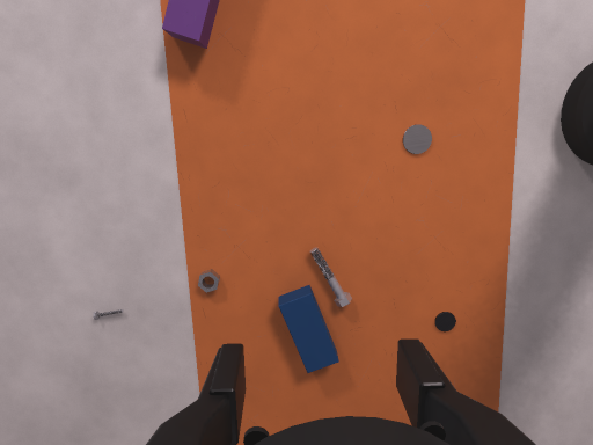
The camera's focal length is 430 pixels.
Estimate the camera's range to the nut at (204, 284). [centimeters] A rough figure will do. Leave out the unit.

36

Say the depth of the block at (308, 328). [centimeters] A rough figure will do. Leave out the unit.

35

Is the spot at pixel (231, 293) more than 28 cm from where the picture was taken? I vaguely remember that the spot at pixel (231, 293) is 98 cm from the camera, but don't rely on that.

yes

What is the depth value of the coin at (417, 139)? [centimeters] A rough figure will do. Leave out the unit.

34

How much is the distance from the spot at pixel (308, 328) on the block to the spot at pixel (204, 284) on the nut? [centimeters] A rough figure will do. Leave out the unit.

9

